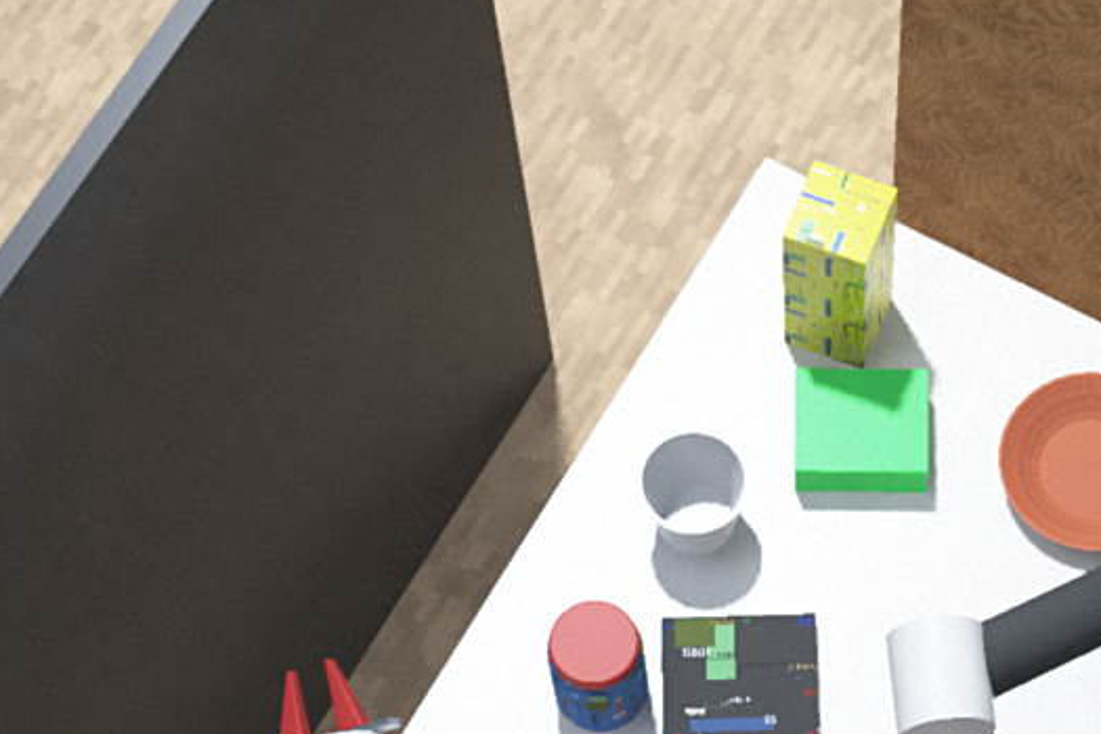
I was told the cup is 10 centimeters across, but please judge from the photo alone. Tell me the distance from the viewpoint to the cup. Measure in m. 2.64
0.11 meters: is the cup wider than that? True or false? false
